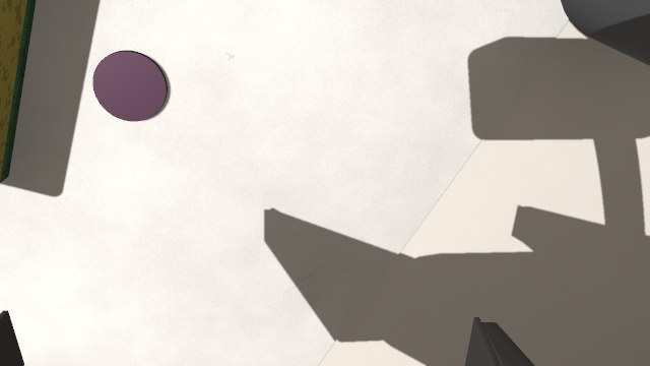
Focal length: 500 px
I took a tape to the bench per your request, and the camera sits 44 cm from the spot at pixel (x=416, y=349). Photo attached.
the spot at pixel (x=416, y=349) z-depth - 44 cm
